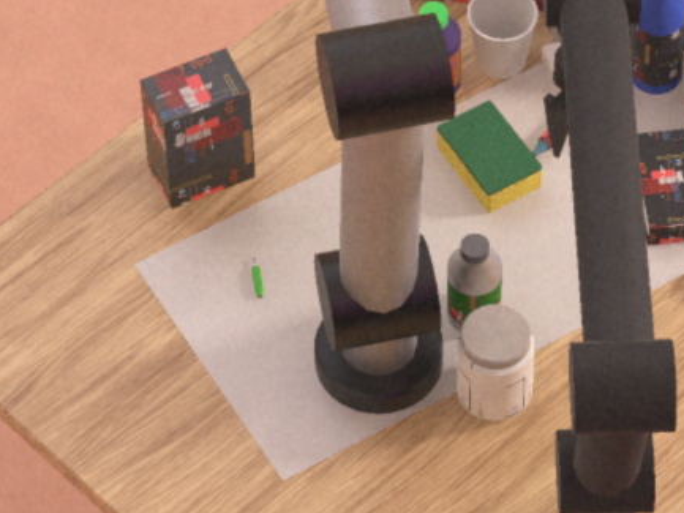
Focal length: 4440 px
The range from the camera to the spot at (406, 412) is 4.59 metres.
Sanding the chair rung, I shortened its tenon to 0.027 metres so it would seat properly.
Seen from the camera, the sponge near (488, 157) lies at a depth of 4.72 metres.
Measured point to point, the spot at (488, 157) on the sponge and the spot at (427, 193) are 0.08 metres apart.
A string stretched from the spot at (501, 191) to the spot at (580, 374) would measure 0.76 metres.
